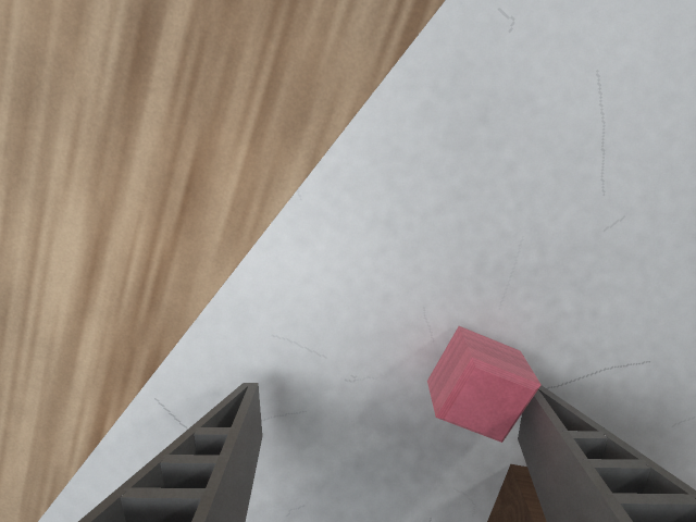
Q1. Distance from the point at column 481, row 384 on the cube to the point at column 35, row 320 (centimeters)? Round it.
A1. The vector from the point at column 481, row 384 on the cube to the point at column 35, row 320 has a length of 12 cm.

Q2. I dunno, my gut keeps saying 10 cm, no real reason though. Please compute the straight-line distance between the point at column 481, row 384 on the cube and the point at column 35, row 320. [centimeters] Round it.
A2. Between the point at column 481, row 384 on the cube and the point at column 35, row 320, the distance is 12 cm.

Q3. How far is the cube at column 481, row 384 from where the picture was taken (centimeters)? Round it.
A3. Relative to the camera, the cube at column 481, row 384 sits at a depth of 12 cm.

